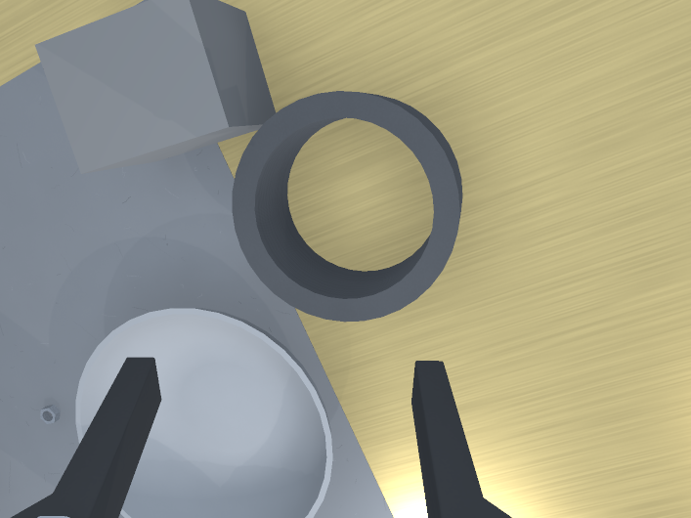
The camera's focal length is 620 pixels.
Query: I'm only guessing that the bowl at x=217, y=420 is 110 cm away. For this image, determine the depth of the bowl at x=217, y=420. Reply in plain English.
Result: Approximately 35 cm.
